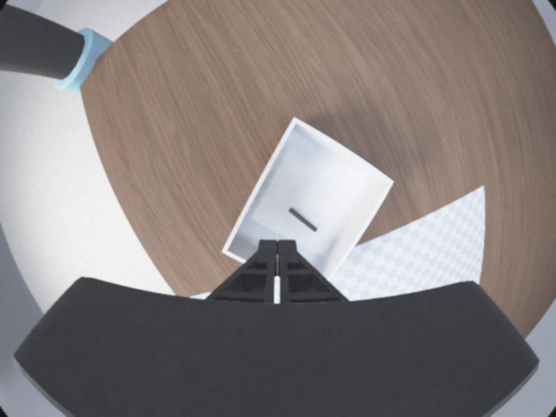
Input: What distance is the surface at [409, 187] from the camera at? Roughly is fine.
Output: 18 cm
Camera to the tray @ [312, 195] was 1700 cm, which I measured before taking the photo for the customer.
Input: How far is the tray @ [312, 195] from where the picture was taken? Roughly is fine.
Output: 1700 cm can't be right. It looks like about 18 cm.
